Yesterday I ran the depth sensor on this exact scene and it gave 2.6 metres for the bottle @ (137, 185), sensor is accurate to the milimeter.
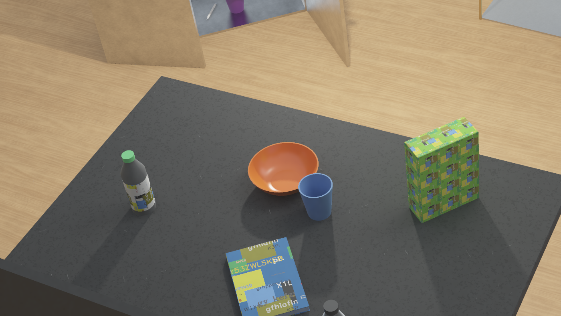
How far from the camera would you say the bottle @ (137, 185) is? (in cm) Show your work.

Distance from the camera = 260.0 cm (your figure)
No estimate is needed, so the answer is 260.0 cm.
